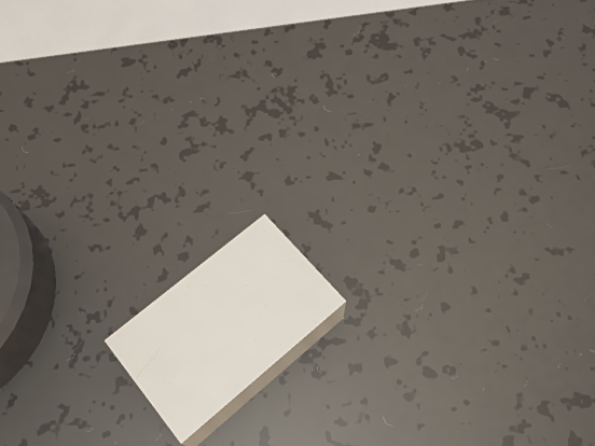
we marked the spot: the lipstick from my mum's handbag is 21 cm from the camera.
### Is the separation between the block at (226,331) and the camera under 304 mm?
Yes.

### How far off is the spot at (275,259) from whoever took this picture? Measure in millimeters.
Approx. 274 mm.

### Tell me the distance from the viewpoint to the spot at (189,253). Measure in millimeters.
Approx. 305 mm.

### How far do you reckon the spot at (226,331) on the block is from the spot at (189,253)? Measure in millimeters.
Approx. 57 mm.

